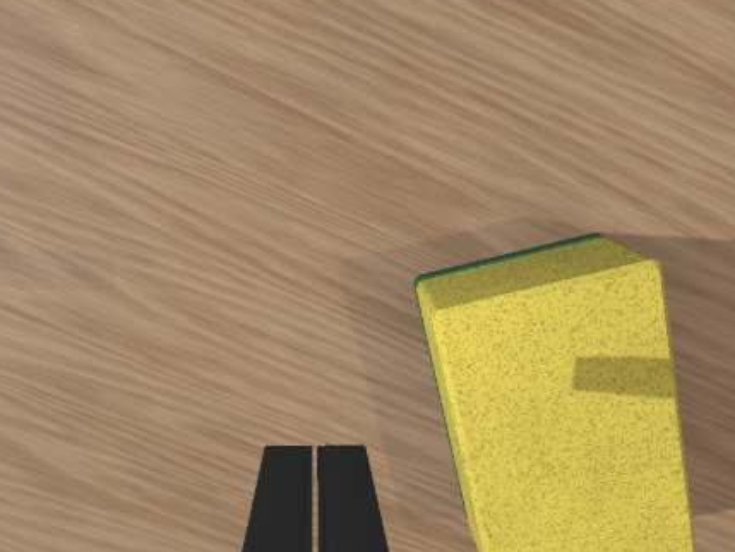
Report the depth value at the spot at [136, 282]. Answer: 215 mm
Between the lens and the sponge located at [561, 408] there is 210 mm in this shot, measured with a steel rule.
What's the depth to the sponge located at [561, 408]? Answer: 210 mm
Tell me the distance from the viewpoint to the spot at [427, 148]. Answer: 224 mm
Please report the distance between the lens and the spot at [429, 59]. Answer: 215 mm
